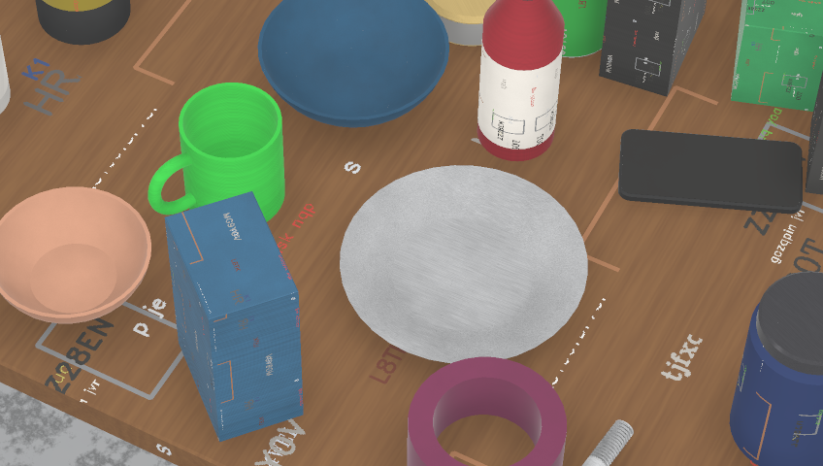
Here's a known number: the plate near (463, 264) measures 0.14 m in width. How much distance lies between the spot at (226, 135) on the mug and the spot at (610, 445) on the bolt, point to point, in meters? 0.3
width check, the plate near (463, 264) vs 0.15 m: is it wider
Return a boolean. false
